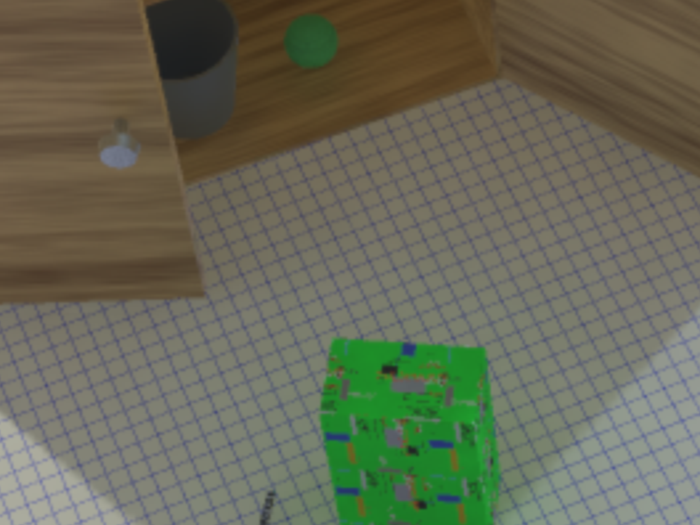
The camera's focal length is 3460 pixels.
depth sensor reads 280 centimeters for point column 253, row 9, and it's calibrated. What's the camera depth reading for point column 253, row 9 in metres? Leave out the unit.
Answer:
2.8
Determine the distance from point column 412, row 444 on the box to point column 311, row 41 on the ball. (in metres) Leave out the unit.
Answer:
0.46
